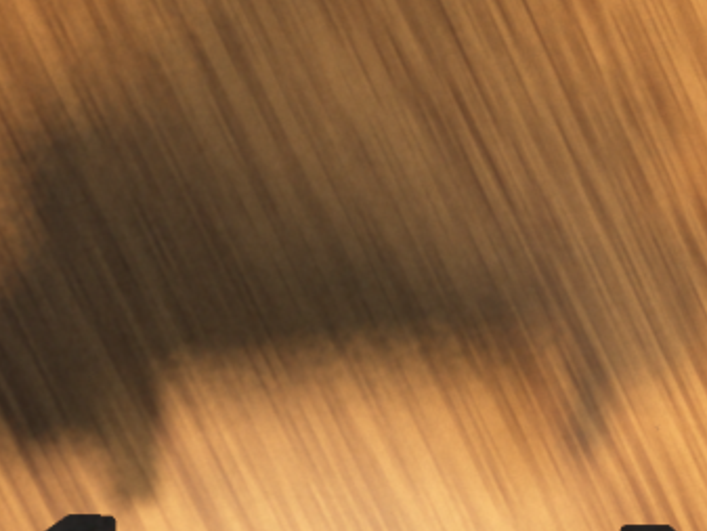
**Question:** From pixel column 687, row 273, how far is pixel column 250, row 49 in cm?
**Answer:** approx. 12 centimetres

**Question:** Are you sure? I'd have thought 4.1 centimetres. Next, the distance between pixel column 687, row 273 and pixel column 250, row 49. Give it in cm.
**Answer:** approx. 12 centimetres

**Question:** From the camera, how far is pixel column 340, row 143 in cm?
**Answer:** approx. 17.4 centimetres

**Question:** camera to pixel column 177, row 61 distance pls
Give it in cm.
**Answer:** approx. 17.2 centimetres

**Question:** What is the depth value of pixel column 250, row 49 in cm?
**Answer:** approx. 17.3 centimetres

